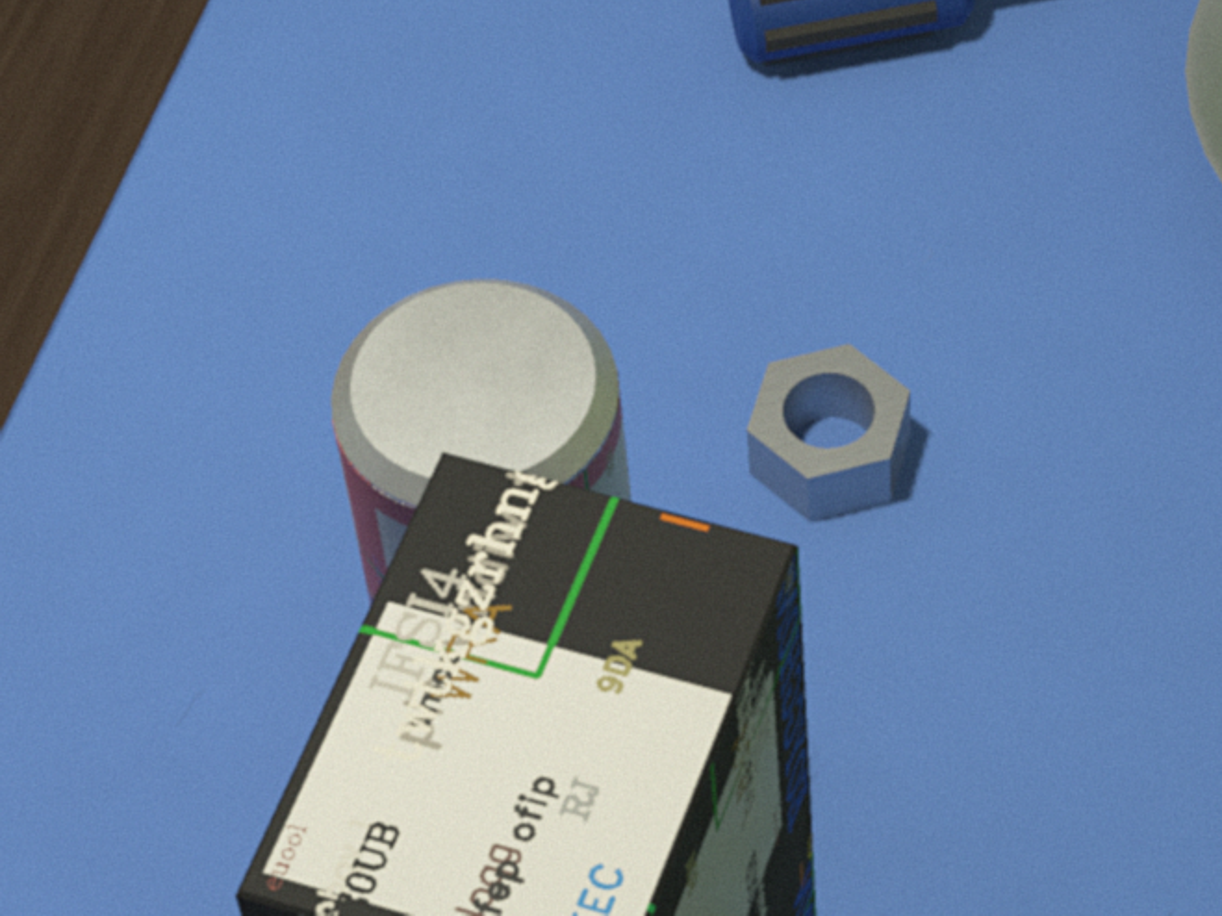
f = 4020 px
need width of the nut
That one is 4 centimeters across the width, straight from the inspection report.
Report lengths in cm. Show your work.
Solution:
True size = 4.0 cm, as given
Answer: 4.0 cm
